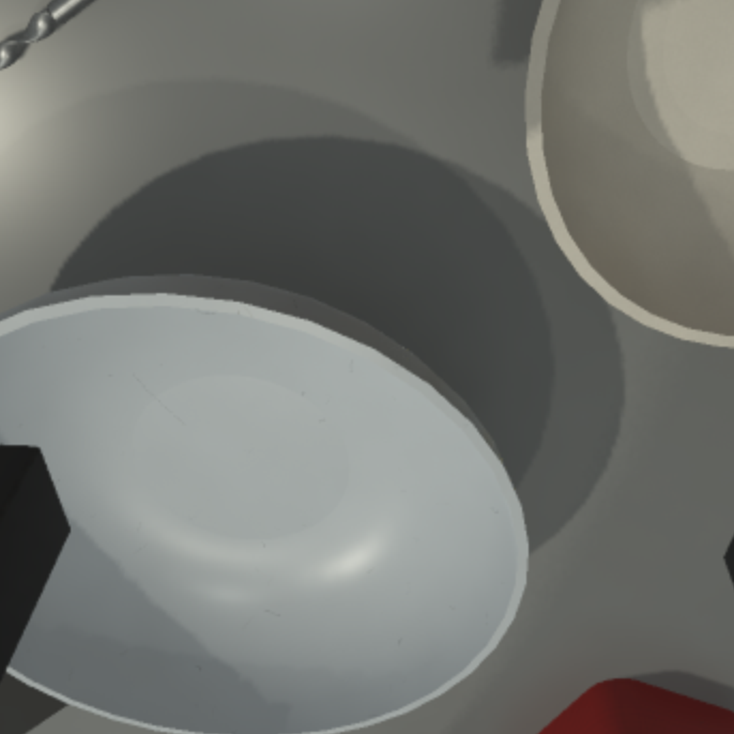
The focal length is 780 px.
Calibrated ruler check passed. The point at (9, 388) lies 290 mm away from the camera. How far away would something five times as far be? 1450 mm.
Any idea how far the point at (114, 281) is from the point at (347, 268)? About 86 mm.
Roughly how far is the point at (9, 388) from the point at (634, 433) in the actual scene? About 244 mm.
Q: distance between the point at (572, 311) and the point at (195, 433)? About 158 mm.
